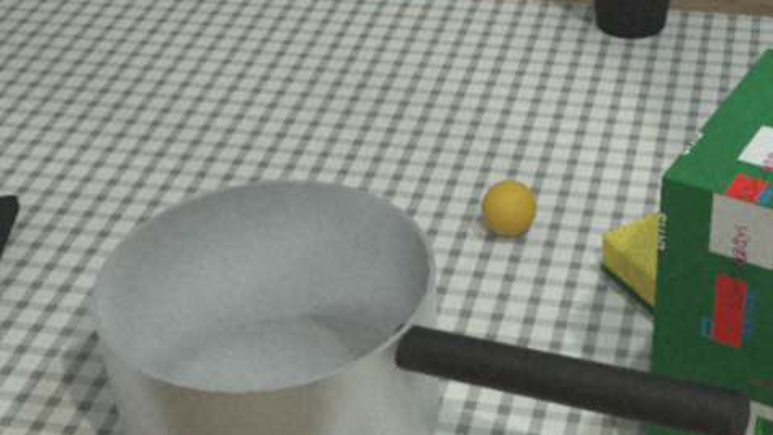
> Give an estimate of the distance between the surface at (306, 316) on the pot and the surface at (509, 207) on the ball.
About 14.1 cm
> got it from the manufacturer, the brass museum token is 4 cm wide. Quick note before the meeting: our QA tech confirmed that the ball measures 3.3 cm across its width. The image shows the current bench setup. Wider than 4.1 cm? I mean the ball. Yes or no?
No
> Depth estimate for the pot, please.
About 83.8 cm
